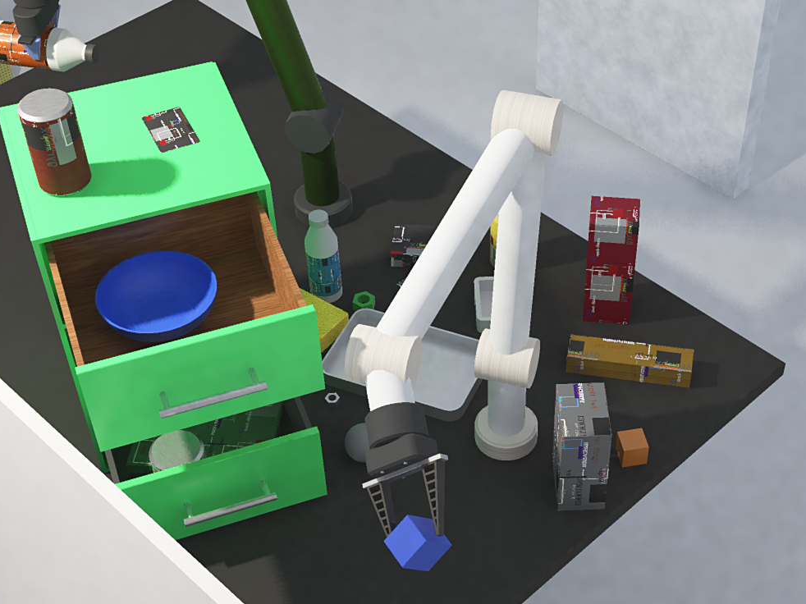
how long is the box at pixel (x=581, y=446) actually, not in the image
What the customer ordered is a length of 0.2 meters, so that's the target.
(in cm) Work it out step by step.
Distance ≈ 197.5 cm
Endpoints: (582, 383), (582, 509)
Span in pixels = 509 - 383 = 126 px
Focal length ≈ 1430 px
Real span = distance * span in pixels / focal length = 197.5 * 126 / 1430 = 17.4 cm
